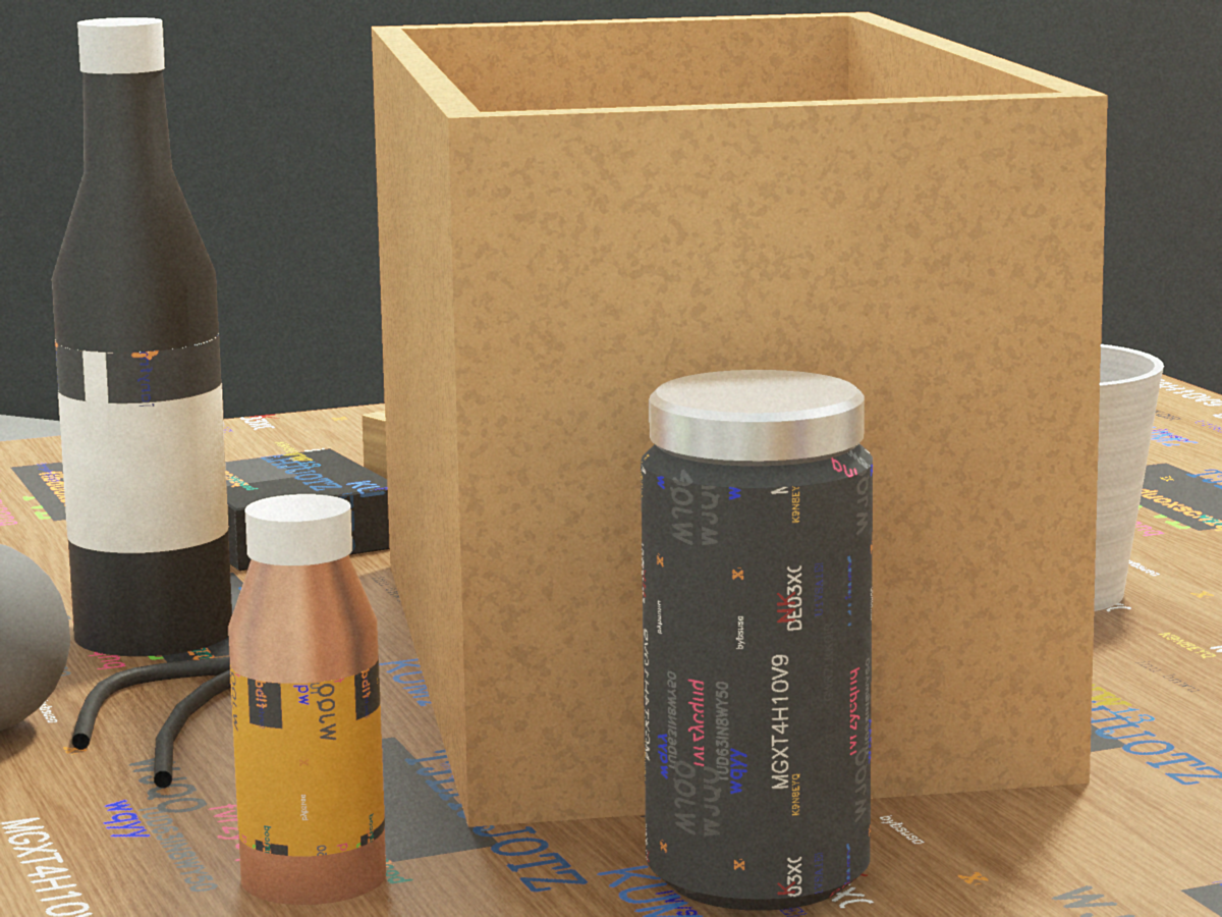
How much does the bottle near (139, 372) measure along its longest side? The true length of the bottle near (139, 372), not its pixel size, is 23.4 cm.
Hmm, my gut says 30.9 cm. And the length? The longest visible dimension of the bottle near (139, 372) is 23.4 cm.
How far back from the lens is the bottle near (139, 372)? The camera is separated from the bottle near (139, 372) by 103.8 cm.
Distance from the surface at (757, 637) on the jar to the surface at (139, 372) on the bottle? Measured point to point, the surface at (139, 372) on the bottle and the surface at (757, 637) on the jar are 33.2 cm apart.
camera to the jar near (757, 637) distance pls Measured from the camera, the jar near (757, 637) is 79.5 cm away.
